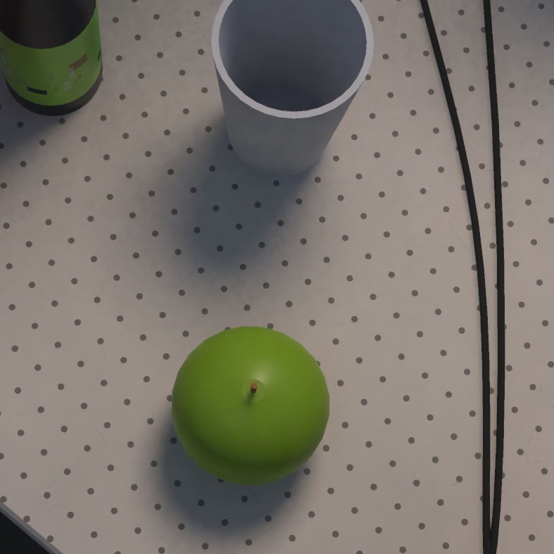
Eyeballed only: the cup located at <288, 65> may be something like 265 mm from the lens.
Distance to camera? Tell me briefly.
936 mm, roughly.
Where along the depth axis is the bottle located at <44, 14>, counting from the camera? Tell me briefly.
I'd say 840 mm.
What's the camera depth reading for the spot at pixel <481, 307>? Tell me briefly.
Its depth is about 934 mm.
